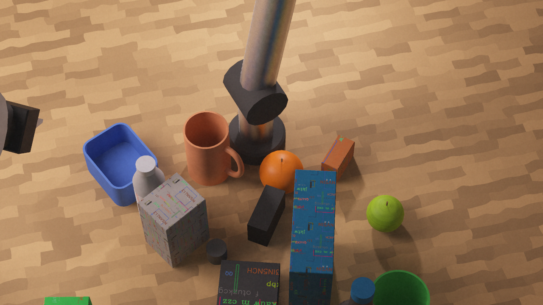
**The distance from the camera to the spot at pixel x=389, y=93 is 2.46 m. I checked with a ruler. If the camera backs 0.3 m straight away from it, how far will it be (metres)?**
2.76

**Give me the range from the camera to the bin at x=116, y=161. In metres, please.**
2.36

